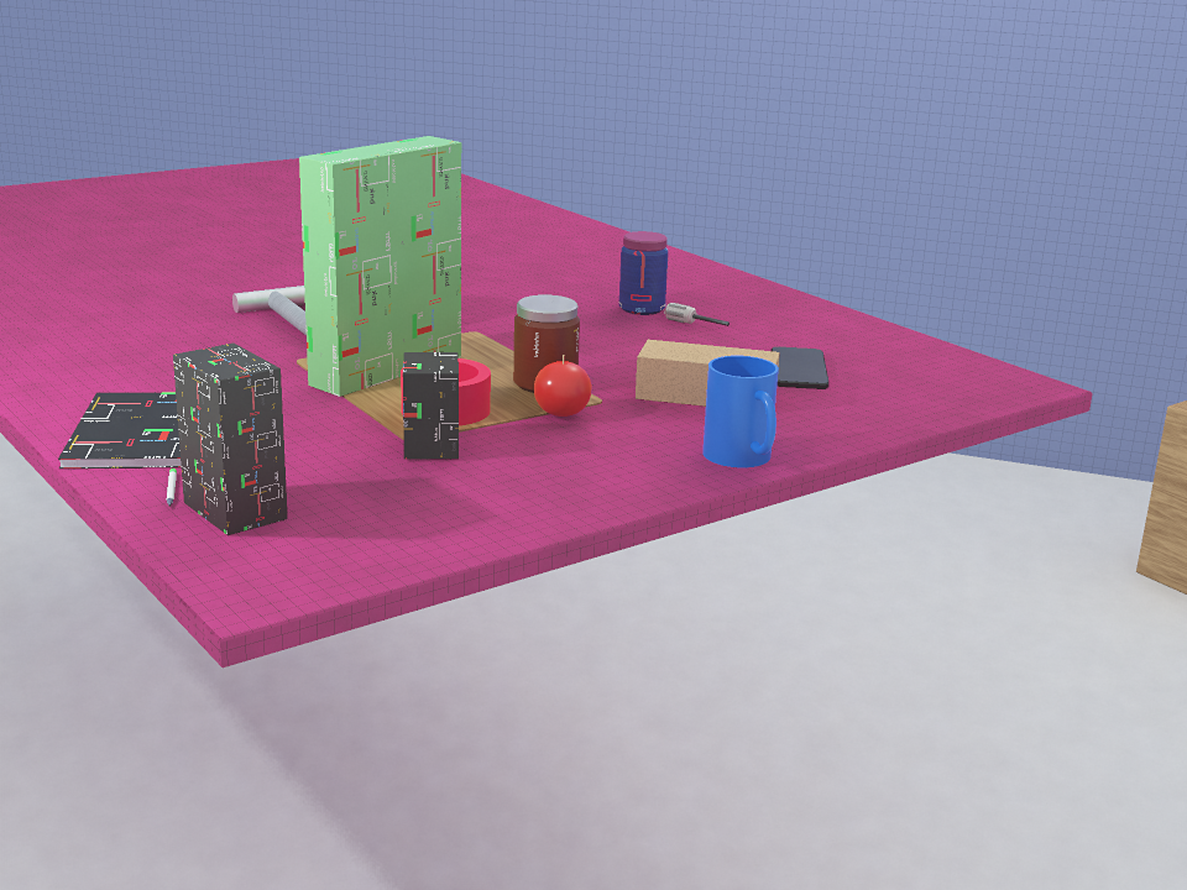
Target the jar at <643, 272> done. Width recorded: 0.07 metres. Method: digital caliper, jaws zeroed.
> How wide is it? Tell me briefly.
0.07 metres
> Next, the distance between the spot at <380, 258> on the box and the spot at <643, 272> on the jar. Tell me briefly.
Straight line: 0.51 metres.
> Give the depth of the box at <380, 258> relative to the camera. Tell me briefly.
It's 1.87 metres away.
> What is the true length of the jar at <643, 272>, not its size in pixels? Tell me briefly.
0.13 metres end to end.
